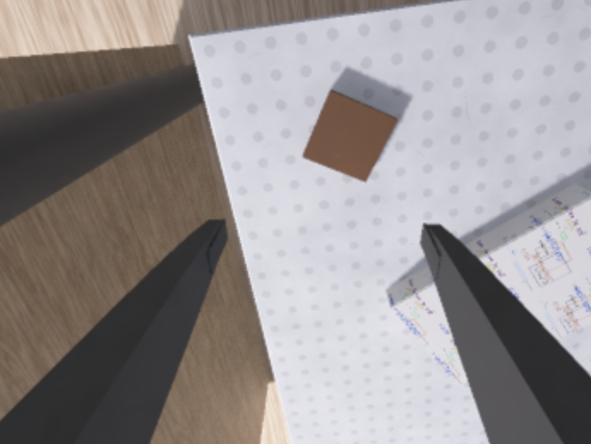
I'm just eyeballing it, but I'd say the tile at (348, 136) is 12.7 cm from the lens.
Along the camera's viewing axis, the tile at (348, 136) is 24.6 cm out.
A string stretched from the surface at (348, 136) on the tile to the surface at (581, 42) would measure 17.3 cm.
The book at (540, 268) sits 27.9 cm from the camera.
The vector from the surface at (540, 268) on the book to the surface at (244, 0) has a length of 87.9 cm.
